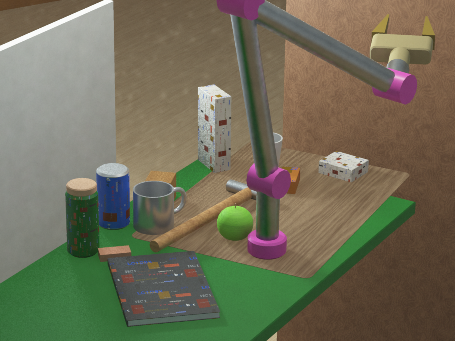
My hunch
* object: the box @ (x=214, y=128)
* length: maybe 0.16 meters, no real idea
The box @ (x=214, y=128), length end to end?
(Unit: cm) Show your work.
Distance from the camera ≈ 338.2 cm
Endpoints: (214, 85), (214, 172)
Span in pixels = 172 - 85 = 87 px
Focal length ≈ 1550 px
True span = distance from the camera · span in pixels / focal length = 338.2 · 87 / 1550 = 19.0 cm
